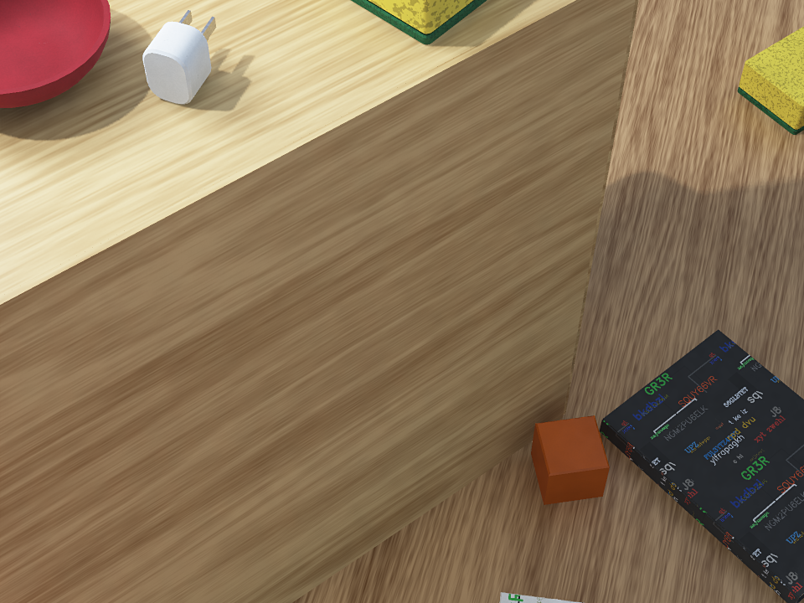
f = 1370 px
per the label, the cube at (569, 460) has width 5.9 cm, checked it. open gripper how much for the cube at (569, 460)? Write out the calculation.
Real span = 5.9 cm, as given
No estimate is needed, so the answer is 5.9 cm.
